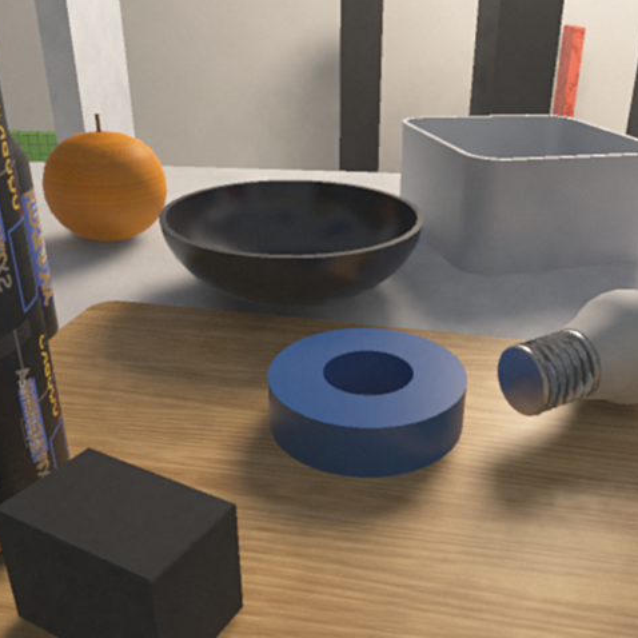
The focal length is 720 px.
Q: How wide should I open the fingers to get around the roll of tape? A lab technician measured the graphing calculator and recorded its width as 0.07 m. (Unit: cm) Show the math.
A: Distance from the camera ≈ 23.7 cm
Endpoints: (268, 403), (463, 403)
Apparent size = 463 - 268 = 195 px
Actual size = distance from the camera · apparent size / focal length = 23.7 · 195 / 720 = 6.4 cm
